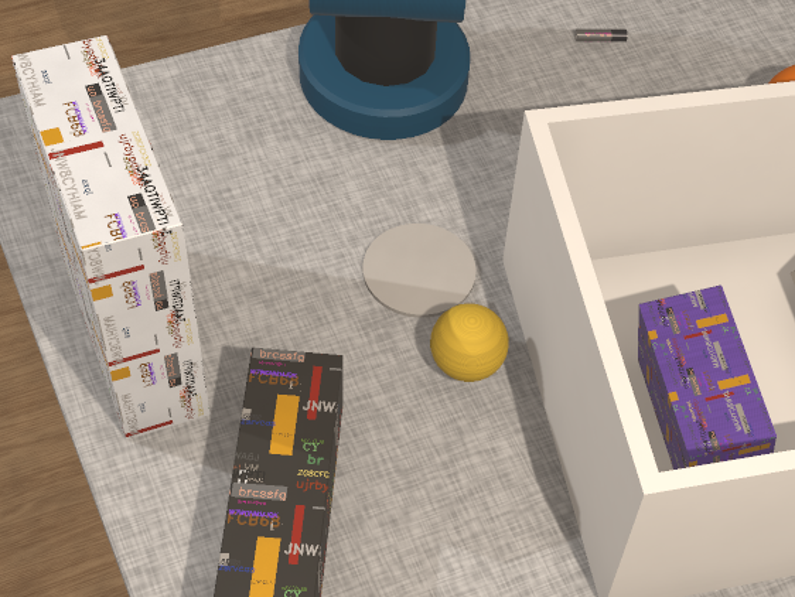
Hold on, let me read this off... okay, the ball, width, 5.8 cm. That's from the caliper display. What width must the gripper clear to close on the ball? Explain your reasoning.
Real span = 5.8 cm, as given
There's nothing to calculate: the width is 5.8 cm.
